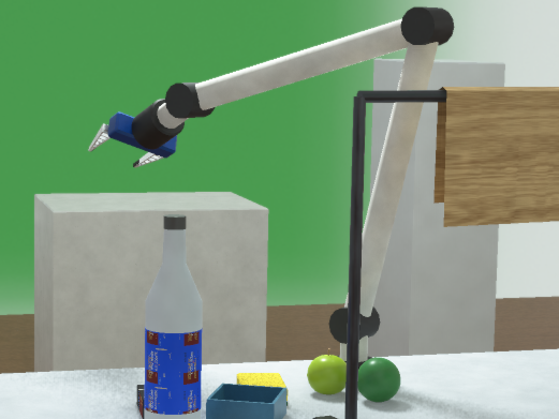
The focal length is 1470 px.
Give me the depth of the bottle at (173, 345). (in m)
1.92 meters
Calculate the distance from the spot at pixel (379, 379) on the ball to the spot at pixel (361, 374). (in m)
0.03 meters
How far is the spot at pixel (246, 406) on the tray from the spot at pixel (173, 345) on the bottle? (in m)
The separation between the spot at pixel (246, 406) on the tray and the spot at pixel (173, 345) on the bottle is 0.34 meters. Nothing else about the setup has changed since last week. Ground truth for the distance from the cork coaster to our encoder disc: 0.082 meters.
0.34 meters
